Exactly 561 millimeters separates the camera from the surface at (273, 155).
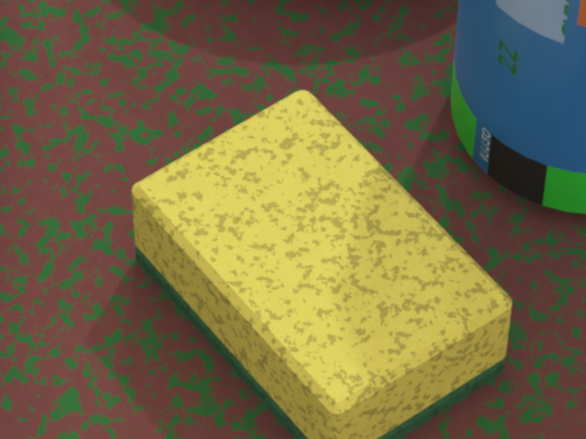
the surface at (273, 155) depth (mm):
561
